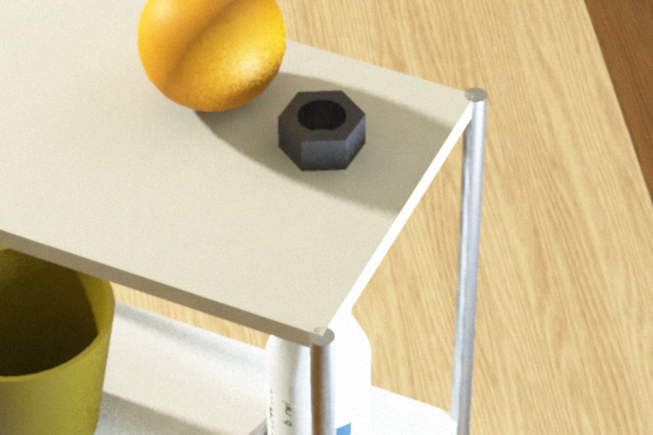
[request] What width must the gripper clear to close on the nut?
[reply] 36 millimeters.
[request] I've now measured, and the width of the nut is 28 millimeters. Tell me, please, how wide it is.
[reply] 28 millimeters.
